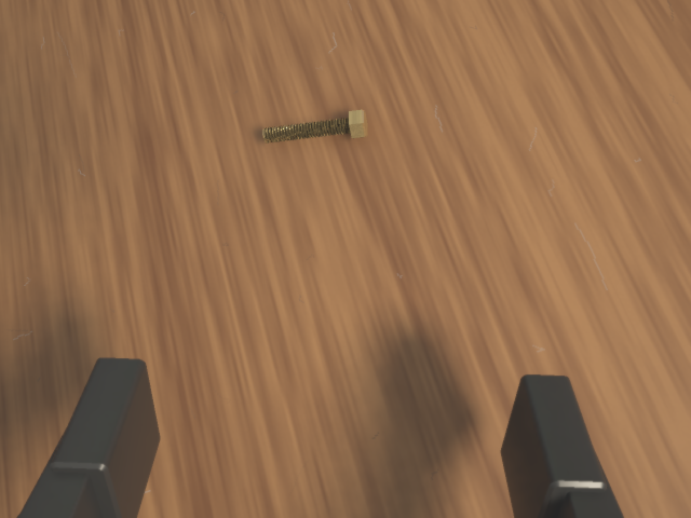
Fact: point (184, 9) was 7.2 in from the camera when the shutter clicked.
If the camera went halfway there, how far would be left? 3.6 in
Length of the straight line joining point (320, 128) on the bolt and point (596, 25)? ~2.7 in
